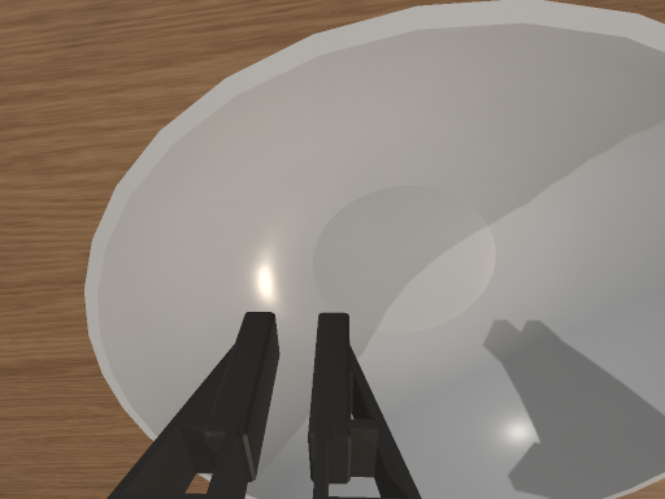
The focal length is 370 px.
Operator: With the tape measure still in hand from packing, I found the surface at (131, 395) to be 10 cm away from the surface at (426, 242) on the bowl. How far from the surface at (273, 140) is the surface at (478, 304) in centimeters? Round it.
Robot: Approx. 10 cm
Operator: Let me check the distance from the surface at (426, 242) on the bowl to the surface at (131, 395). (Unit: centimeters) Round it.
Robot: 10 cm
